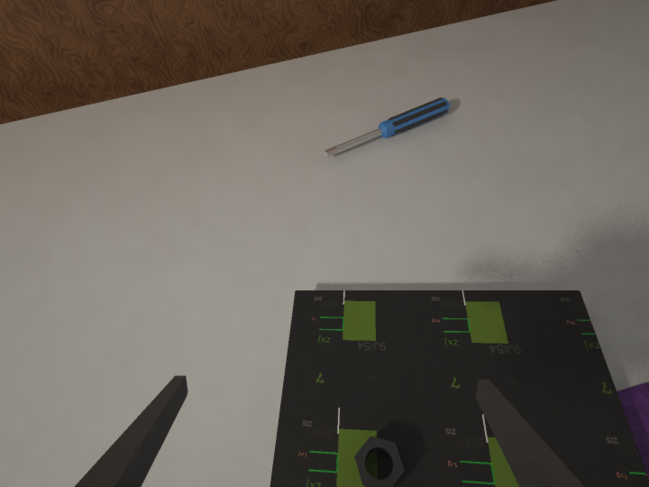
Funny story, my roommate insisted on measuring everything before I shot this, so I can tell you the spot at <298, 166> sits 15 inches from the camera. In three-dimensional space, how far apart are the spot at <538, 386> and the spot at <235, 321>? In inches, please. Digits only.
8.3
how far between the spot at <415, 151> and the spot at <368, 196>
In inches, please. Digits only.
2.9
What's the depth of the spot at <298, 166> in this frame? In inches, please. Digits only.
15
